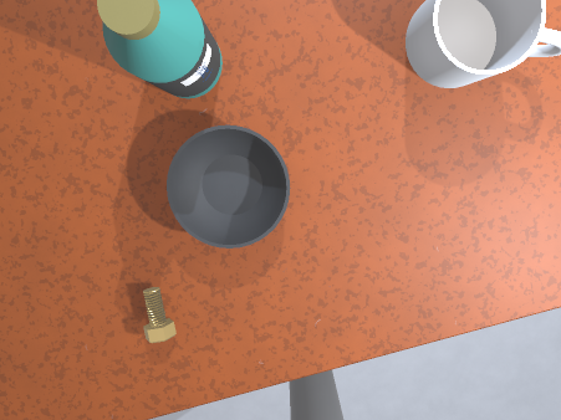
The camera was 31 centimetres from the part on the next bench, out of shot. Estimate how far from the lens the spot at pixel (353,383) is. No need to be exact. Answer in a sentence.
That's 139 centimetres.

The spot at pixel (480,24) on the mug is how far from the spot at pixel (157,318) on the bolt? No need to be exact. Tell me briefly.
About 38 centimetres, straight-line.

